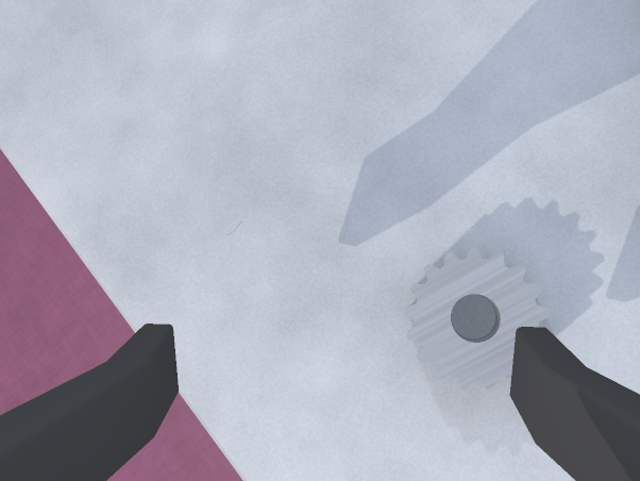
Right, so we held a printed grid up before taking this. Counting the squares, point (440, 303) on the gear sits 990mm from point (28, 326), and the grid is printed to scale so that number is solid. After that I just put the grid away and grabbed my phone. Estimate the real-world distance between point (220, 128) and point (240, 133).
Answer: 6mm
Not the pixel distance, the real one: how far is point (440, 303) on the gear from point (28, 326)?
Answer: That's given as 990mm.
